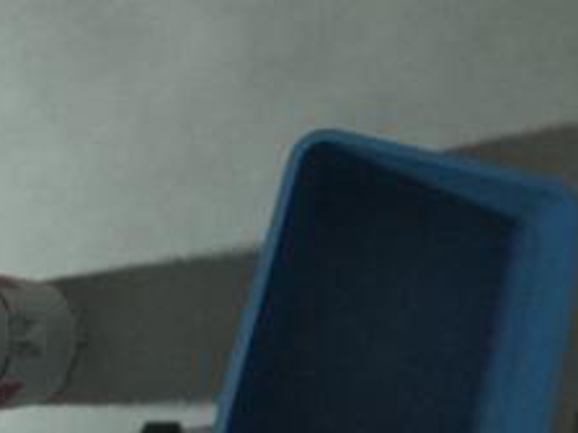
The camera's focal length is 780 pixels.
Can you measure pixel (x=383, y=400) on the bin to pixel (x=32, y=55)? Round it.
~23 cm.
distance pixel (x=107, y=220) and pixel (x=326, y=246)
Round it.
~10 cm.
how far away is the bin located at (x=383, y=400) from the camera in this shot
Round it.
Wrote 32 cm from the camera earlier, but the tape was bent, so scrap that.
~33 cm.
